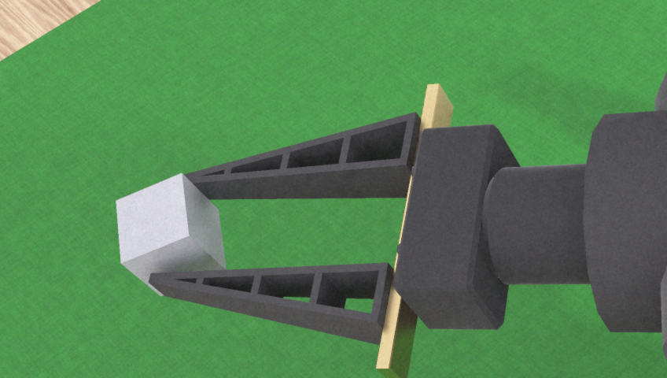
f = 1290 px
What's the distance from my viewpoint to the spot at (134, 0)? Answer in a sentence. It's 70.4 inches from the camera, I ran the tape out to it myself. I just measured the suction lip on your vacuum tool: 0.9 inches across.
The distance from the camera to the spot at (134, 0) is 70.4 inches.
